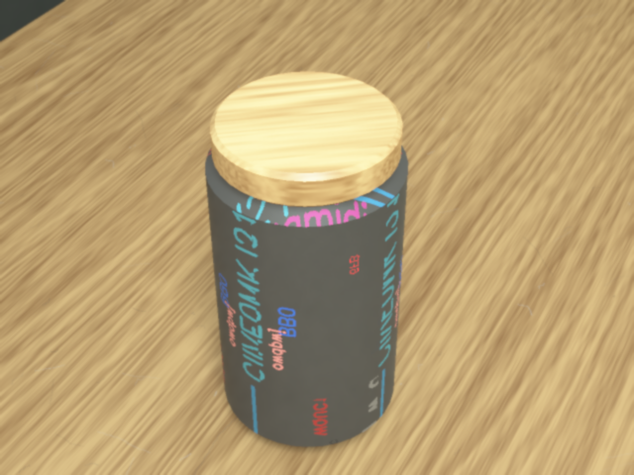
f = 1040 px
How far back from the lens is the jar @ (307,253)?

38 cm

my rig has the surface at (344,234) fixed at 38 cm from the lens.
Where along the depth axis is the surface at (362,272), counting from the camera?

39.7 cm

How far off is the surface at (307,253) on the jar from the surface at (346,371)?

6.9 cm

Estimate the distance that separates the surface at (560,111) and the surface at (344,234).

33.5 cm

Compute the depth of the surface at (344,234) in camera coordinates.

38 cm

